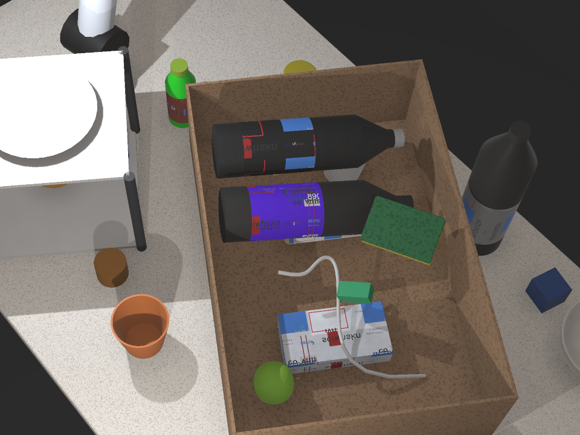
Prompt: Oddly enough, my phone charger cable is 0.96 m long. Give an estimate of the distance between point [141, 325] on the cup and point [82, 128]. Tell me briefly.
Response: Around 0.33 m.

